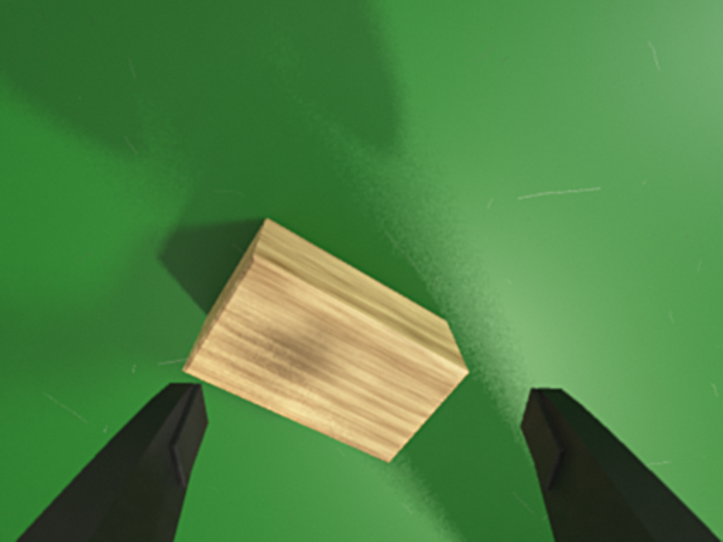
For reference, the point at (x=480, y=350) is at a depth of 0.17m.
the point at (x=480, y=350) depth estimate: 0.17m
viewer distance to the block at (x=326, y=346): 0.129m
